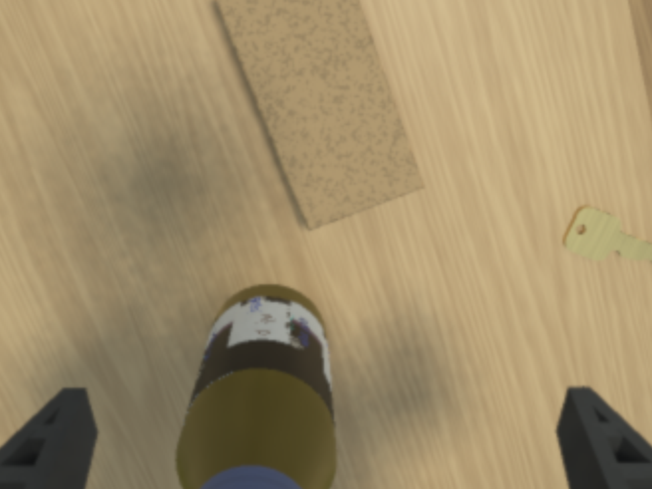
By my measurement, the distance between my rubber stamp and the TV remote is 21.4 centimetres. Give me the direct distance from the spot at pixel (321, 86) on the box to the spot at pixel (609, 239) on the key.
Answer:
Somewhere around 12.6 centimetres.
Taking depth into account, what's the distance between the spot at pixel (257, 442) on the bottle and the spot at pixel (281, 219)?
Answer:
They're about 11.3 centimetres apart.
